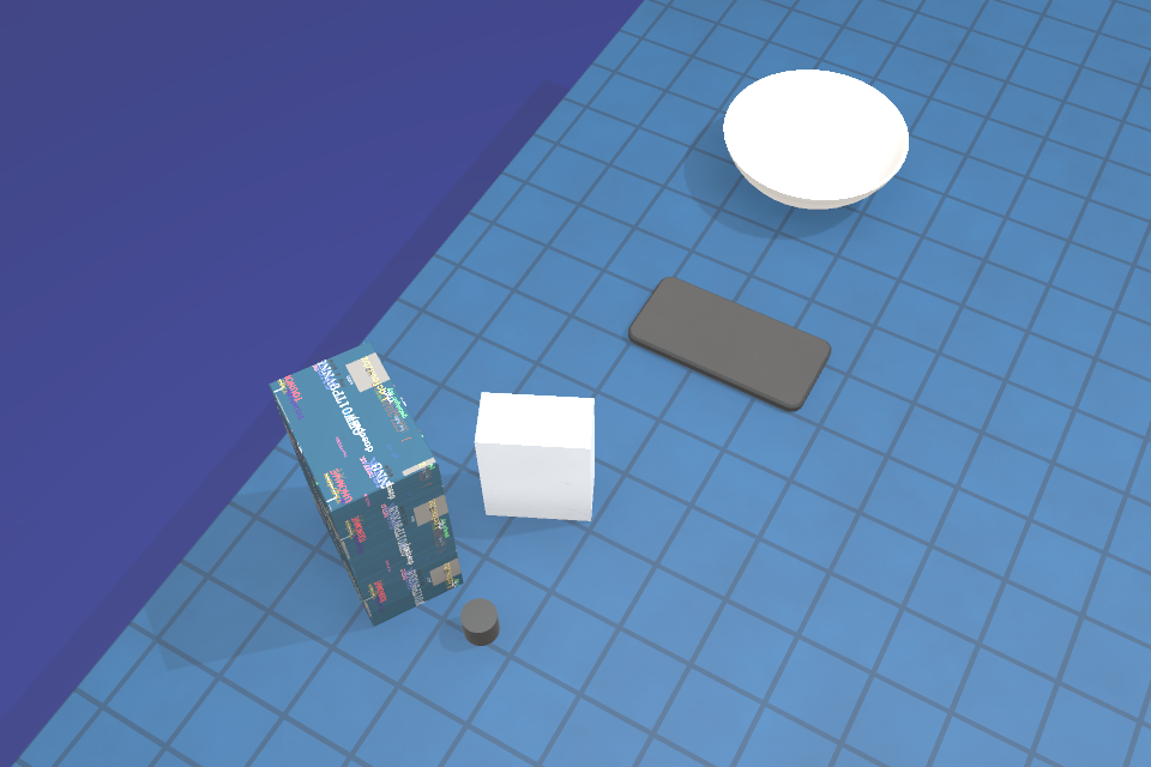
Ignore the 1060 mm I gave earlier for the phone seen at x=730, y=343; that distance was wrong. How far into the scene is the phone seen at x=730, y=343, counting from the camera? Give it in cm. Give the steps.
True size ≈ 14.0 cm
Edge pixels: (644, 304), (815, 380)
Size in pixels = √((815 − 644)² + (380 − 304)²) = 187 px
Focal length ≈ 1220 px
Depth = focal length × true size ÷ size in pixels = 1220 × 14.0 ÷ 187 = 91.3 cm
